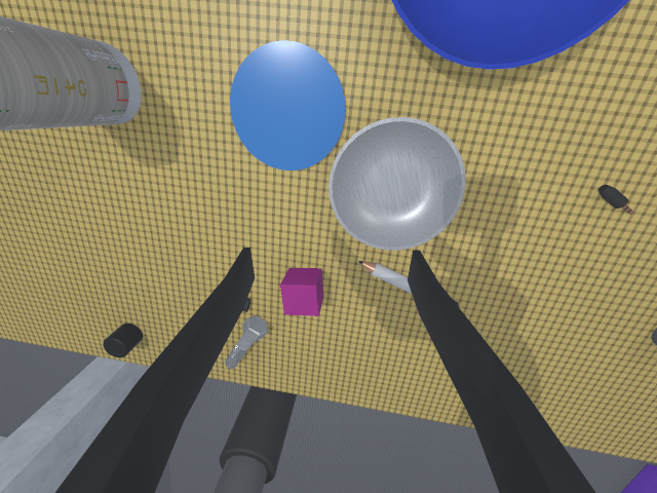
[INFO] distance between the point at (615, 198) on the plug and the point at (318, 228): 25 cm
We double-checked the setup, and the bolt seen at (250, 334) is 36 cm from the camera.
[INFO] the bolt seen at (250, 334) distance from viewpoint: 36 cm
